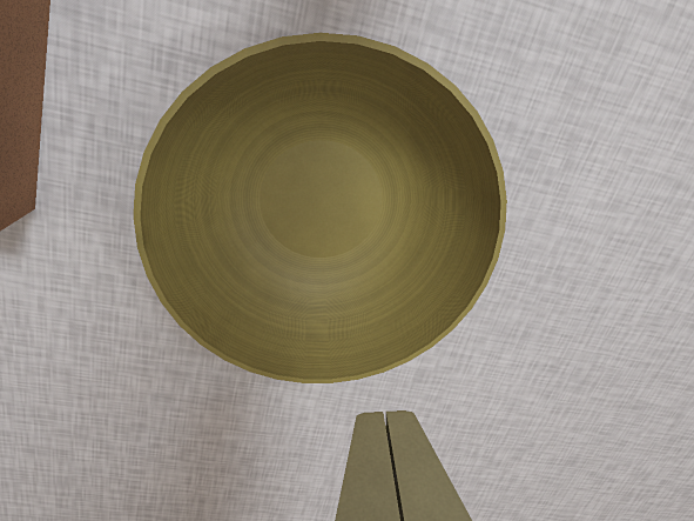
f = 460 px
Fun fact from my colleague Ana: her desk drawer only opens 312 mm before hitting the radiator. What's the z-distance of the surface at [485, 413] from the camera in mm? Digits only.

358

